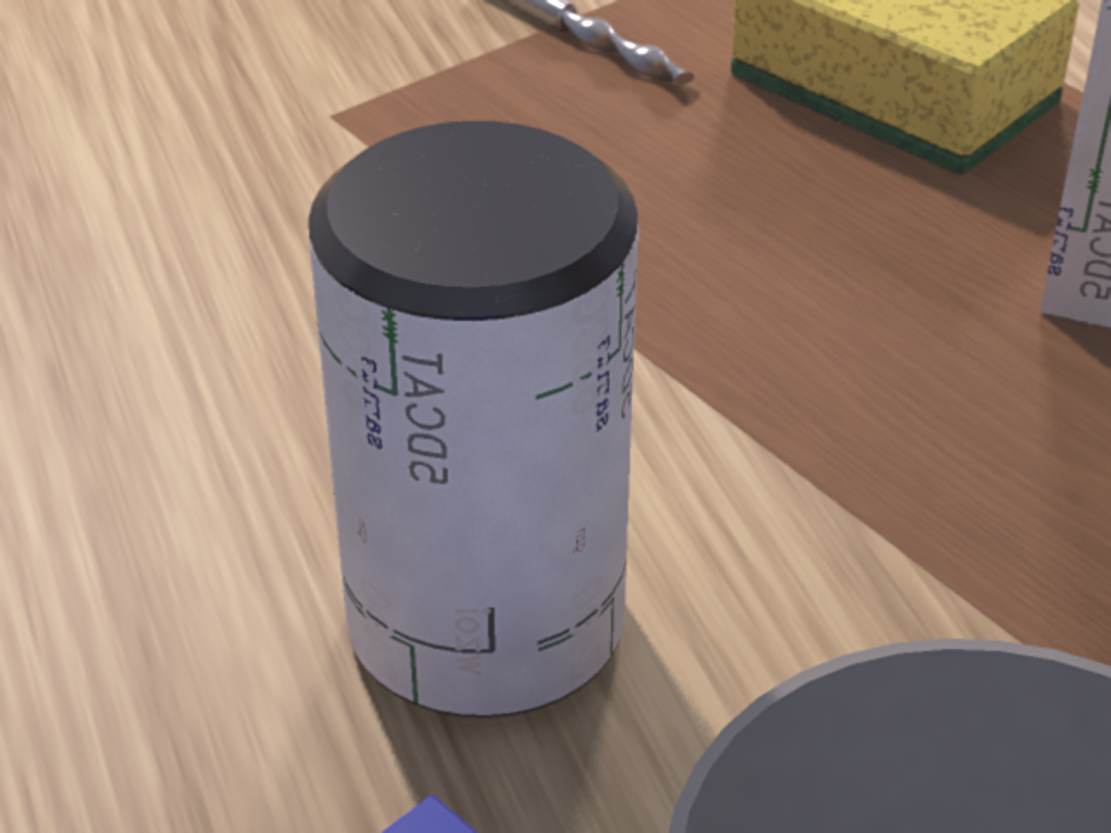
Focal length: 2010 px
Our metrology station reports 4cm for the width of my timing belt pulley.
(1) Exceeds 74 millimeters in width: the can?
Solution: no
